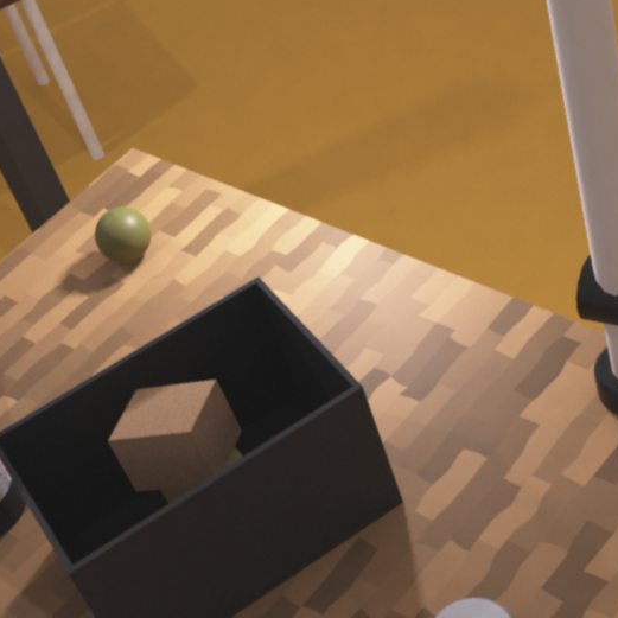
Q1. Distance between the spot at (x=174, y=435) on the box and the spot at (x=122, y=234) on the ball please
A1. 0.47 metres.

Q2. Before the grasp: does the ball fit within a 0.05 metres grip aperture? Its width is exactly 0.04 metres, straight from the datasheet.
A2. Yes.

